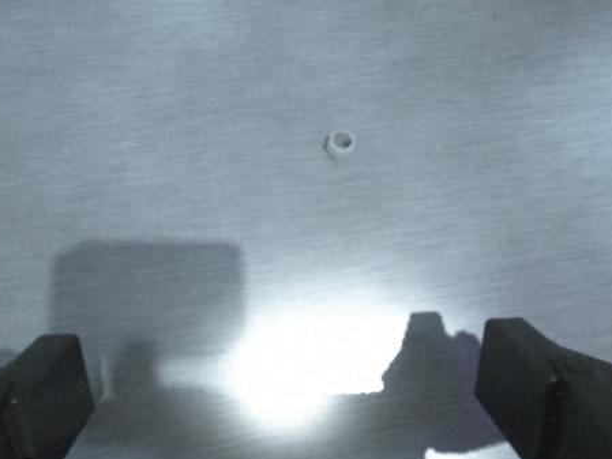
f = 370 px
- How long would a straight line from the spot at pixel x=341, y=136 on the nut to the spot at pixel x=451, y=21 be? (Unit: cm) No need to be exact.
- Approximately 8 cm.
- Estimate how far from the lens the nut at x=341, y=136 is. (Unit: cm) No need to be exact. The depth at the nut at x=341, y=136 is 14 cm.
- According to the information above, 14 cm.
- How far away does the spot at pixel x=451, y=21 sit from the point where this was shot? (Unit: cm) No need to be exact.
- Depth: 16 cm.
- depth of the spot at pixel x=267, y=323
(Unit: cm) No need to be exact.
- Depth: 12 cm.
